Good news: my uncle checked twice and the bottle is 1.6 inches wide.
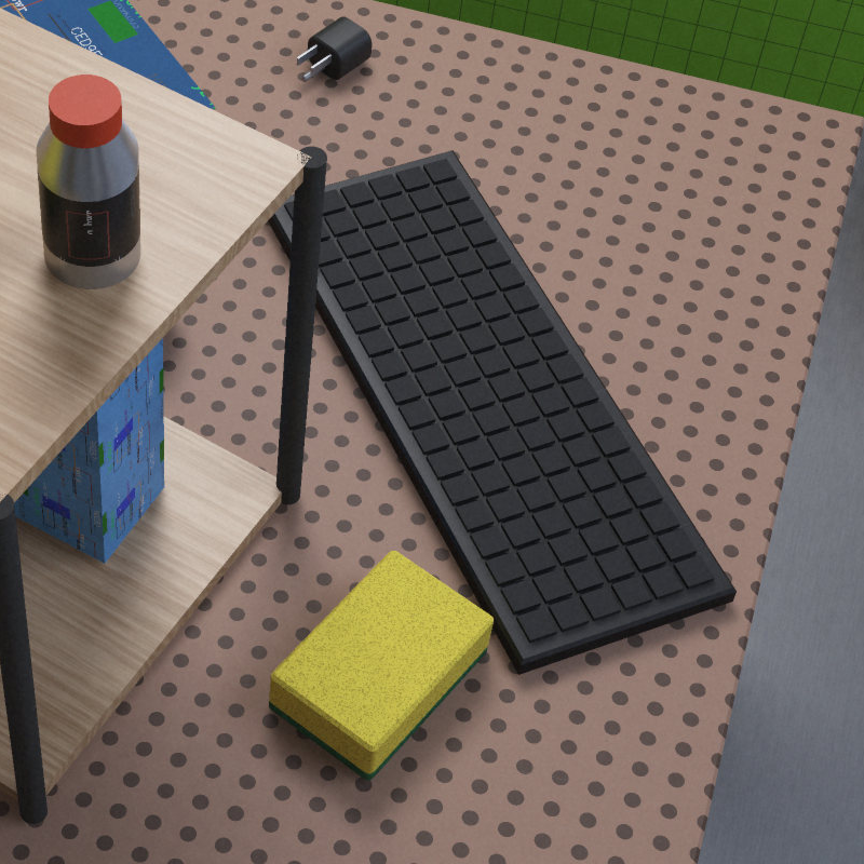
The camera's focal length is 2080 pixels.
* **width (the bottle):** 1.6 inches
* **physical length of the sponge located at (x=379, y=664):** 4.2 inches
